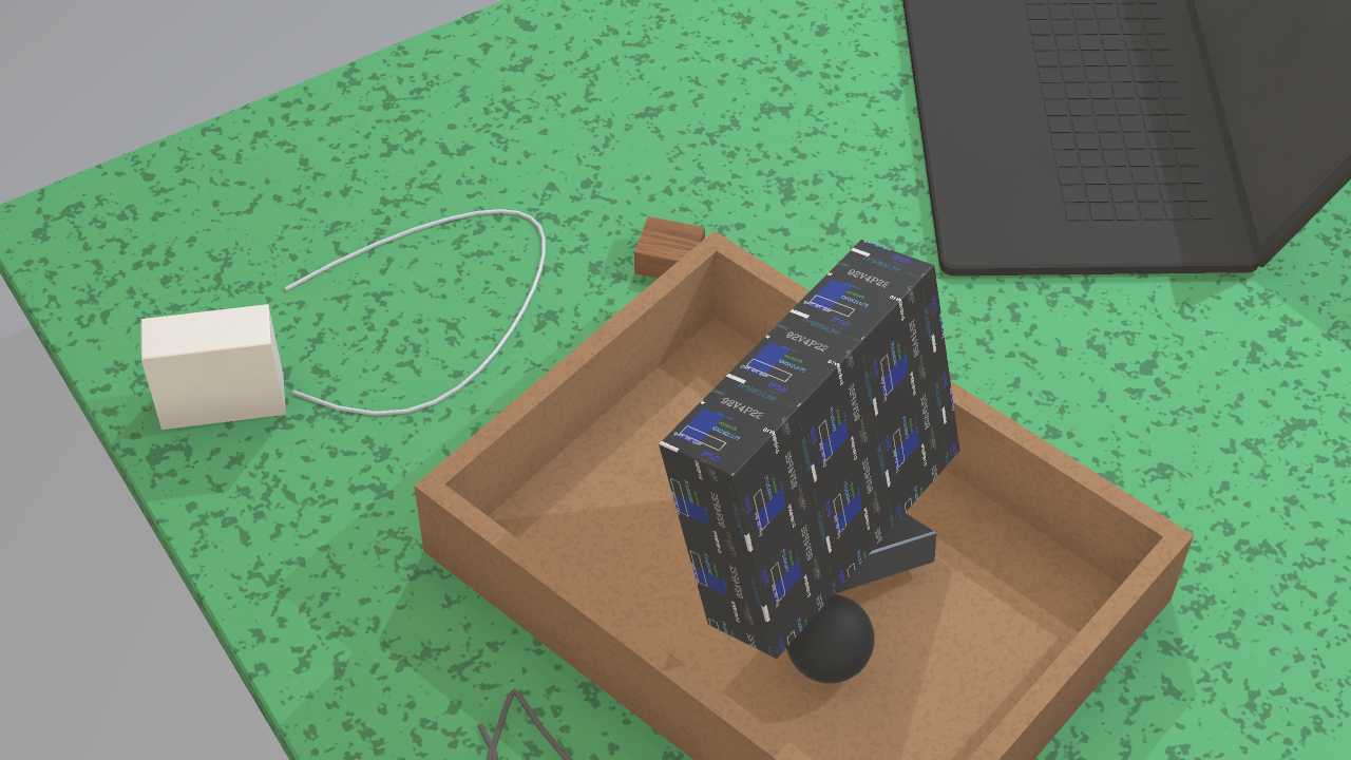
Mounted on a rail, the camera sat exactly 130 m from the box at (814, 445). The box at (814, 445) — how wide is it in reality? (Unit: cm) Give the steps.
130 m can't be right, so I'll go by the picture.
Depth ≈ 130.0 cm
Opposite edges: (695, 577), (939, 299)
Apparent size = √((939 − 695)² + (577 − 299)²) = 370 px
Focal length ≈ 2110 px
Real size = depth × apparent size ÷ focal length = 130.0 × 370 ÷ 2110 = 22.8 cm
